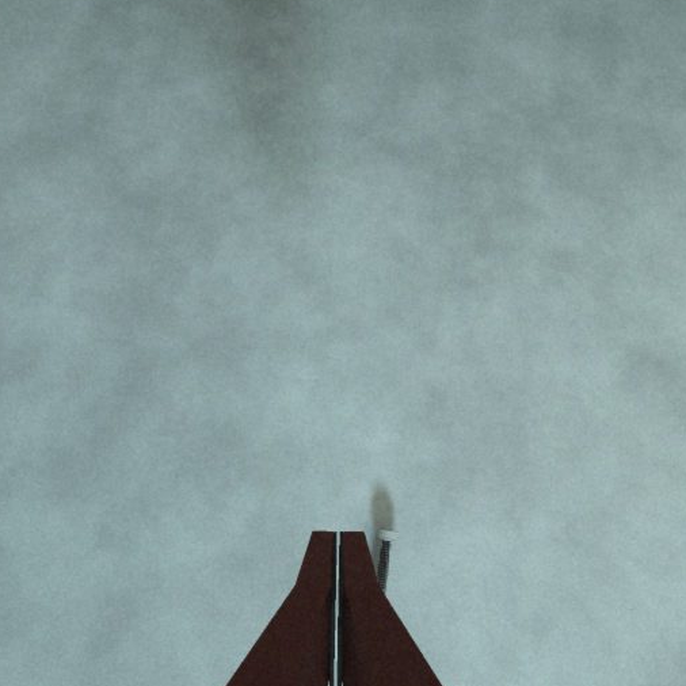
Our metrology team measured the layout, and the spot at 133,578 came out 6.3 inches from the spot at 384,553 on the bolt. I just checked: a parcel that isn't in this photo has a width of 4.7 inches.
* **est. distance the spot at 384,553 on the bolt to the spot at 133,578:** 6.3 inches
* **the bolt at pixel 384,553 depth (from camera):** 11.8 inches
